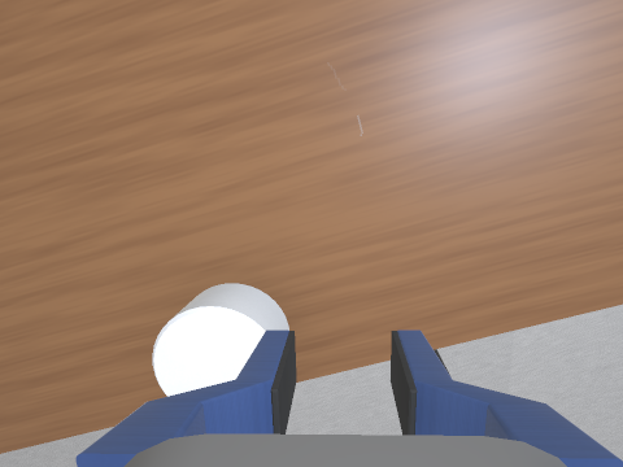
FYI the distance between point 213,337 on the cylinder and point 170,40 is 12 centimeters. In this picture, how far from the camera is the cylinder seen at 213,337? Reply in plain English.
It's 13 centimeters away.
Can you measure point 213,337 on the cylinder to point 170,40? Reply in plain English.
I get 12 centimeters.
